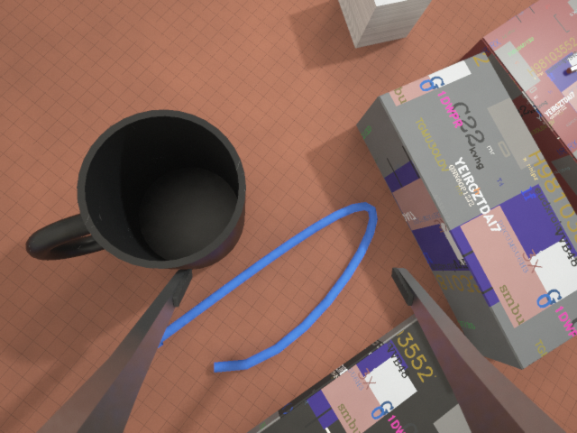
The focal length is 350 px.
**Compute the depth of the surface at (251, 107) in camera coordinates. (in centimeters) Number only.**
24.1

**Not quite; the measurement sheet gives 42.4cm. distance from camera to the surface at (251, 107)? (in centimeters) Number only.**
42.4

